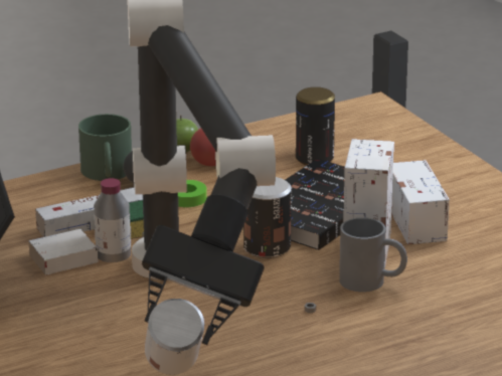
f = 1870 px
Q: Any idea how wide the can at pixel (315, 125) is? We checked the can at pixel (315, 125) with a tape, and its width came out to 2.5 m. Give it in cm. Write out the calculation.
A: 2.5 m can't be right, so I'll go by the picture.
Depth ≈ 315.8 cm
Opposite edges: (296, 125), (334, 125)
Span in the image = 334 − 296 = 38 px
Actual span = depth × span in the image ÷ focal length = 315.8 × 38 ÷ 1870 = 6.4 cm
